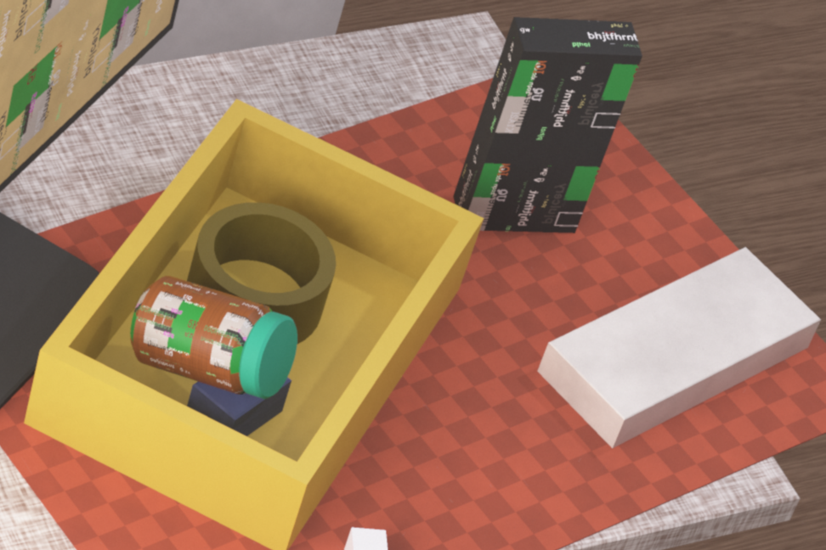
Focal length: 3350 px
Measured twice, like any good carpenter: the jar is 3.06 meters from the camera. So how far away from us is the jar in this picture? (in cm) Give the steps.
Distance from the camera = 306.0 cm (as stated)
So the depth is 306.0 cm.
